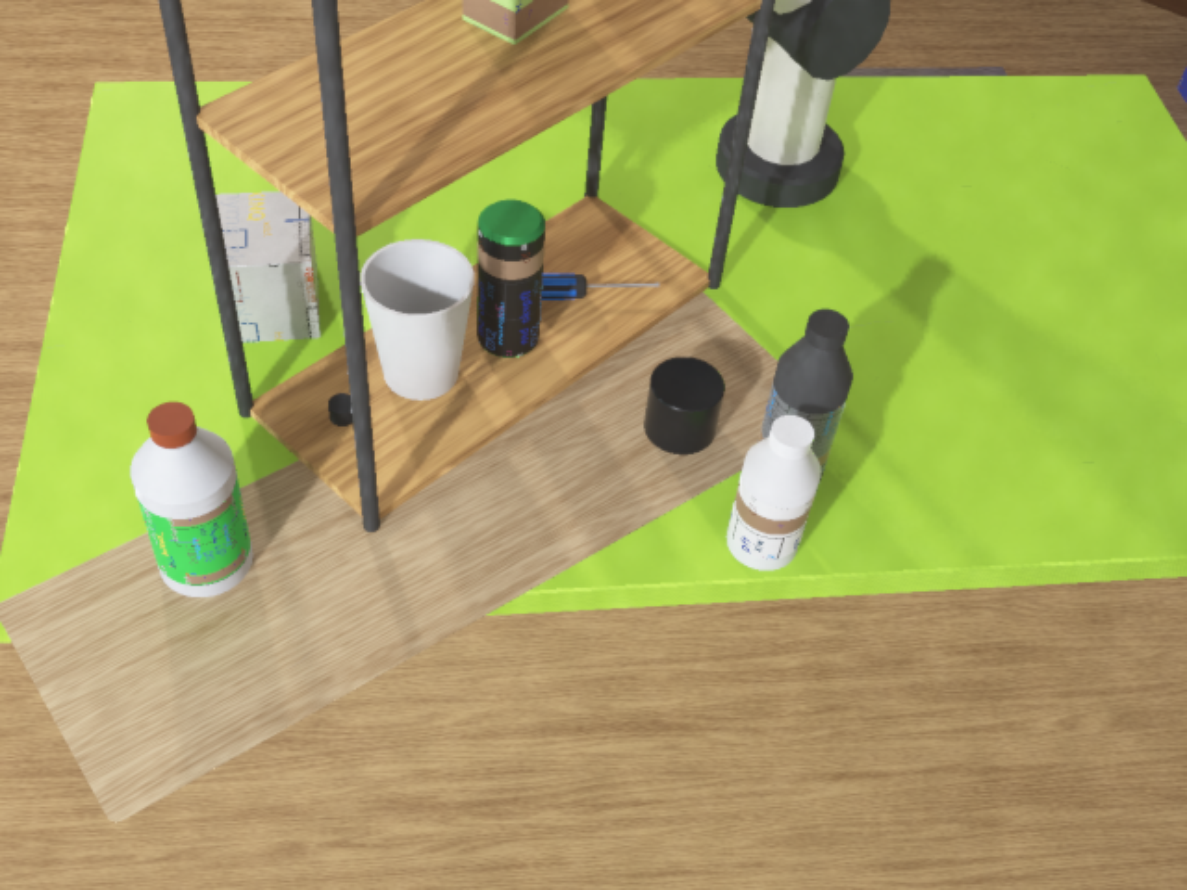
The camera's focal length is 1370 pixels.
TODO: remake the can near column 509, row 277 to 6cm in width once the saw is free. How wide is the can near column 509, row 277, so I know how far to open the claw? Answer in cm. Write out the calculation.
Depth: about 109.1 cm
Edge pixels: (477, 279), (542, 279)
Span in pixels = 542 - 477 = 65 px
Physical span = depth * span in pixels / focal length = 109.1 * 65 / 1370 = 5.2 cm
